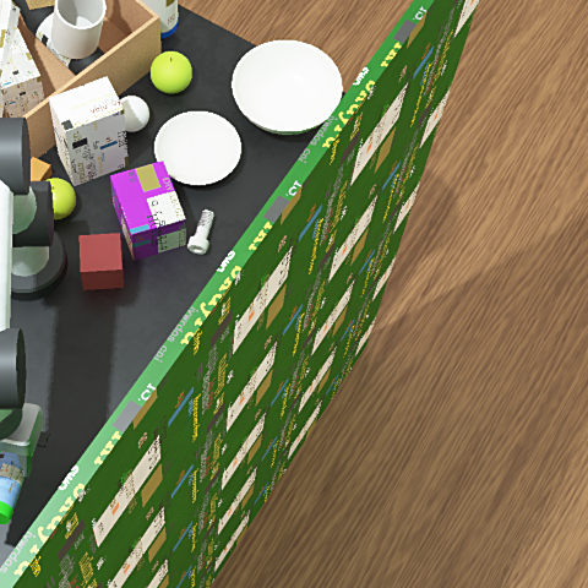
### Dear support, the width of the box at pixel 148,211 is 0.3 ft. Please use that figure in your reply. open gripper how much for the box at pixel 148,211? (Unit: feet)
0.3 ft

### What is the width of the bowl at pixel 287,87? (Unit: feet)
0.5 ft

